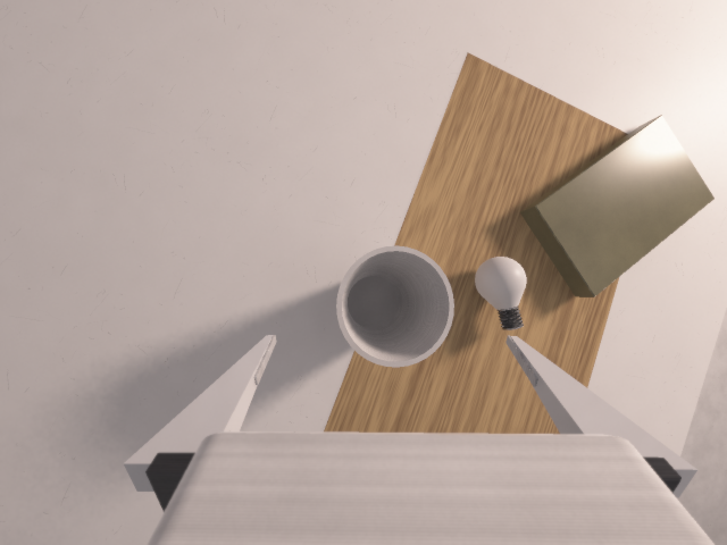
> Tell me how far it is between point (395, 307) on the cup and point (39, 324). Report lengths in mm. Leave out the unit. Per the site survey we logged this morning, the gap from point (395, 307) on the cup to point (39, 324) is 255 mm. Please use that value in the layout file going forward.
255
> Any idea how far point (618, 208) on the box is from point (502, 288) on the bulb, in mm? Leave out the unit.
138
